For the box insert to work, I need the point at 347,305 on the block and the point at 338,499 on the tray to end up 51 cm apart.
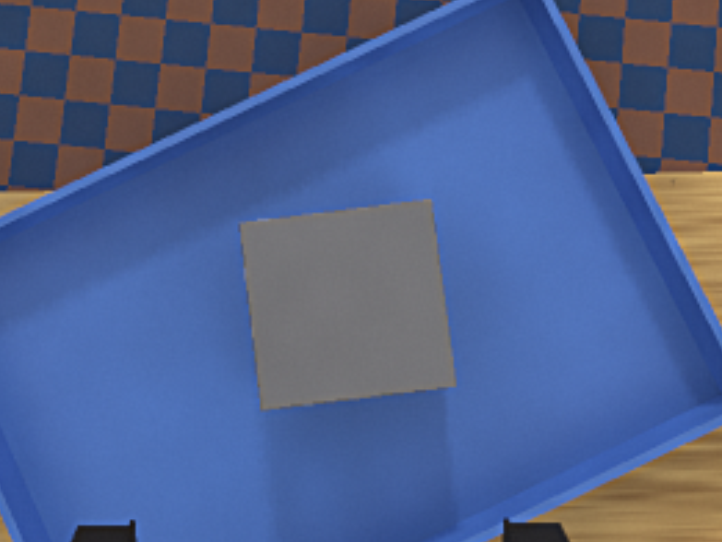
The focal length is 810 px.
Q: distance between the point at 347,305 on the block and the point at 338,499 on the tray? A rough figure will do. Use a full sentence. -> The segment joining the point at 347,305 on the block and the point at 338,499 on the tray has a length of 7 cm.
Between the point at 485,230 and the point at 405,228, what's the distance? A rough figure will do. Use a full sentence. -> In the real scene, the point at 485,230 and the point at 405,228 are separated by 5 cm, point to point.
